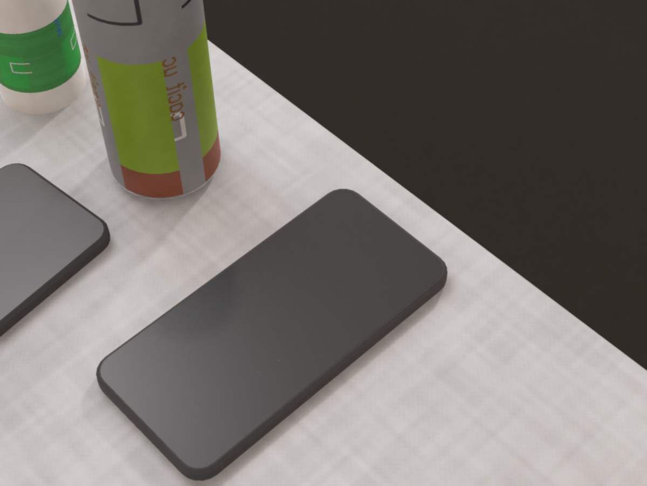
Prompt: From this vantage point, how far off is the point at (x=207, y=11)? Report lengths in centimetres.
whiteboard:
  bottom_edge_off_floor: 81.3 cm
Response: 103.8 cm

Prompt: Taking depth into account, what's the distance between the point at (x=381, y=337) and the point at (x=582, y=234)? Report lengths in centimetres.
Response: 34.6 cm

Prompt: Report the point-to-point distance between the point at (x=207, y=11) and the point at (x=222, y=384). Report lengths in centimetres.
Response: 60.9 cm

